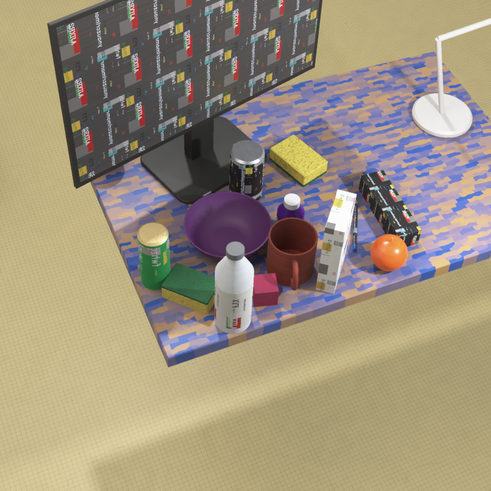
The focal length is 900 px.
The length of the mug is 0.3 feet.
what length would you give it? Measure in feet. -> 0.3 feet
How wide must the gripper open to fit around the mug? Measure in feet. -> roughly 0.2 feet
